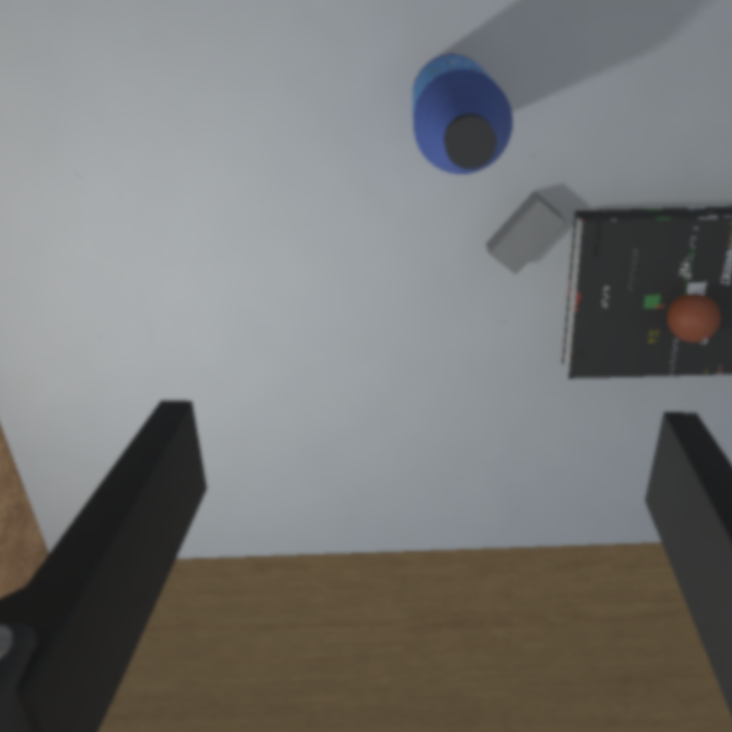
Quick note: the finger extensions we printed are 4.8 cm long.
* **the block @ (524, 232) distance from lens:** 56.9 cm
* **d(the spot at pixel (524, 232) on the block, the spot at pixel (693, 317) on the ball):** 16.1 cm
